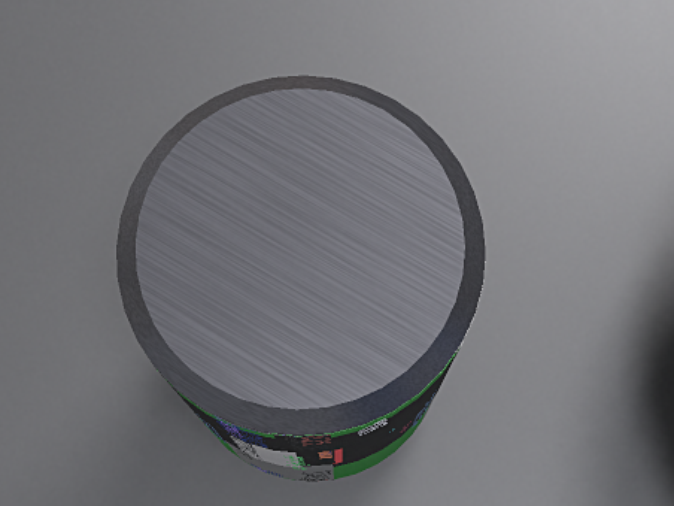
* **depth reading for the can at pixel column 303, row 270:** 24.1 centimetres
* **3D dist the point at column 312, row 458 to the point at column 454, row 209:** 7 centimetres
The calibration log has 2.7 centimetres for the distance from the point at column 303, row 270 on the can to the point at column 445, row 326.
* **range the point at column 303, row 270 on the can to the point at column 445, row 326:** 2.7 centimetres
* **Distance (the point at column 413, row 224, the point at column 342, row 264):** 1.5 centimetres
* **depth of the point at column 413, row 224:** 24.8 centimetres
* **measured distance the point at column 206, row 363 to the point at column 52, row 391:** 13.6 centimetres
